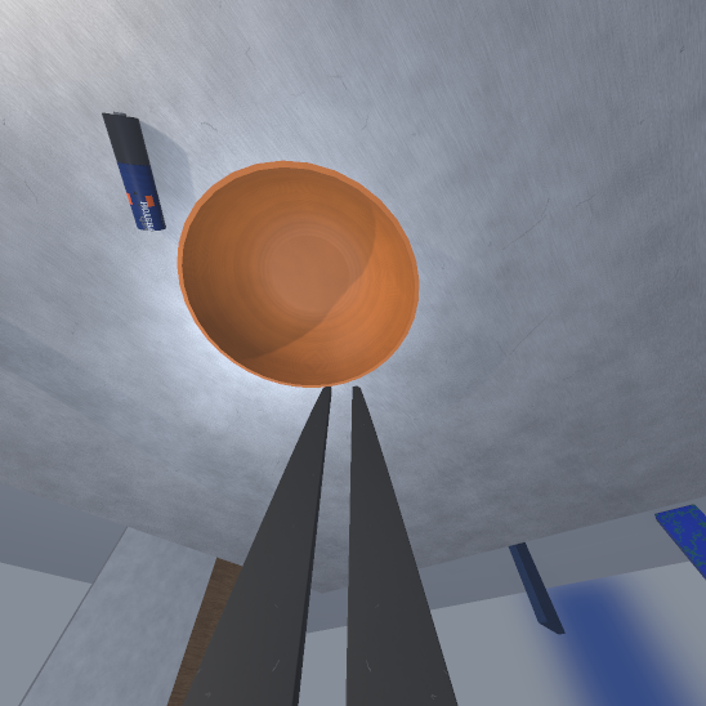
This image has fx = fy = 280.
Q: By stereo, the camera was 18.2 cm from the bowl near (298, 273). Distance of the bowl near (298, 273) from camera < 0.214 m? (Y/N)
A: Y
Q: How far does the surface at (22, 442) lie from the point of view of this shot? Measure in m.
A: 0.293
